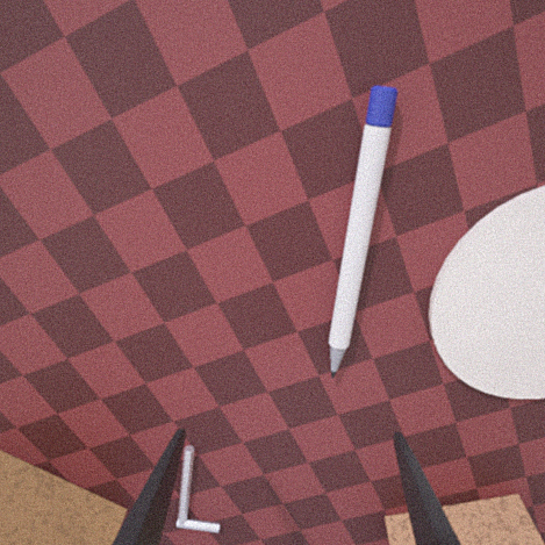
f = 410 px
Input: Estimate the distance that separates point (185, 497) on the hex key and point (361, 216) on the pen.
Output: Point (185, 497) on the hex key and point (361, 216) on the pen are 7.4 in apart.
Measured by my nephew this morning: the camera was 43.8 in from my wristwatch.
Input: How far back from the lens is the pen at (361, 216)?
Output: The distance between the lens and the pen at (361, 216) is 5.9 in.
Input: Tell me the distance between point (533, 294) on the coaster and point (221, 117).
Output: As the crow flies, point (533, 294) on the coaster to point (221, 117) is 5.6 in.
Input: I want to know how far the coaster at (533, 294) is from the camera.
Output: The coaster at (533, 294) has a depth from the camera of 6.4 in.
